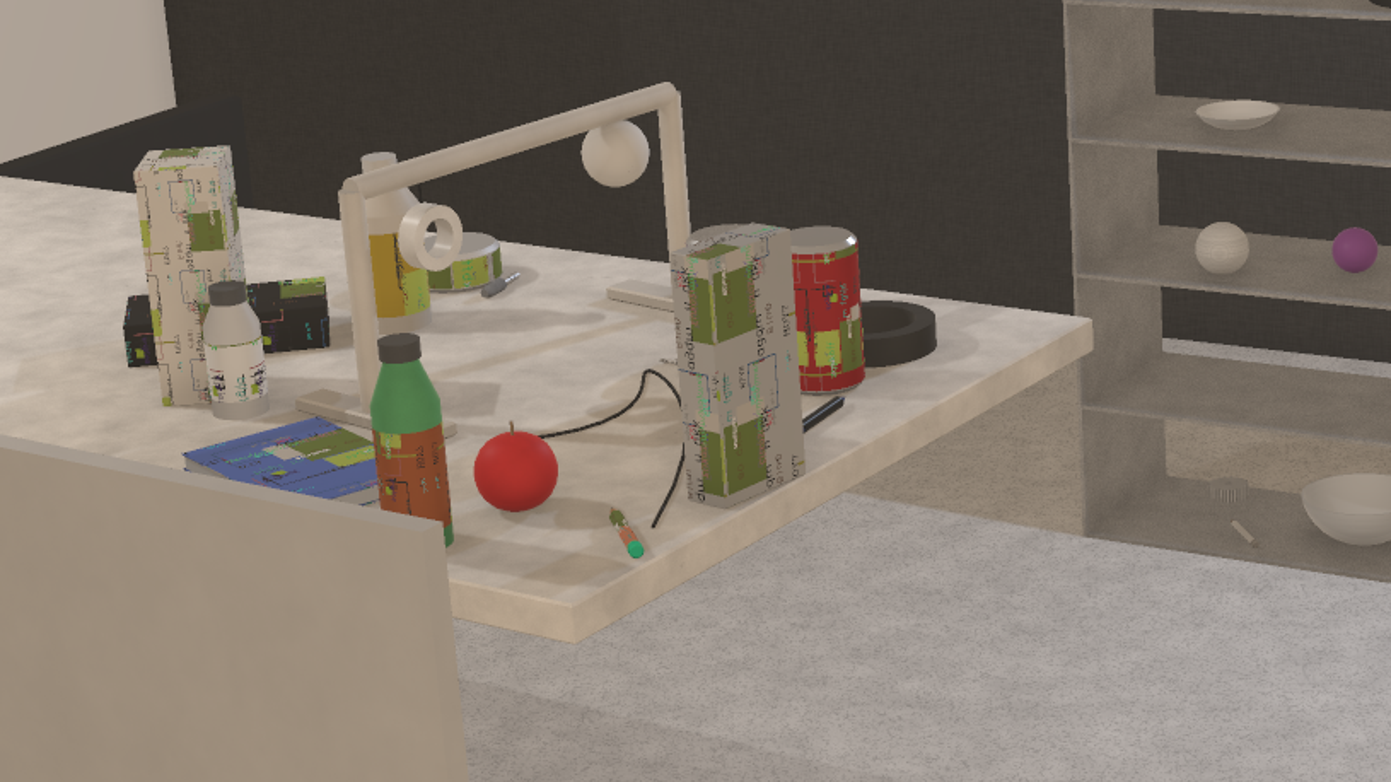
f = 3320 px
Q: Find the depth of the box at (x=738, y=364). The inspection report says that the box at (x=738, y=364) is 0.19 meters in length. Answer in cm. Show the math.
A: Physical size ≈ 19.0 cm (your figure)
Edges: (729, 231), (748, 498)
Size in the image = sqrt((748 - 729)^2 + (498 - 231)^2) = 268 px
Depth = focal length * physical size / size in the image = 3320 * 19.0 / 268 = 235.4 cm
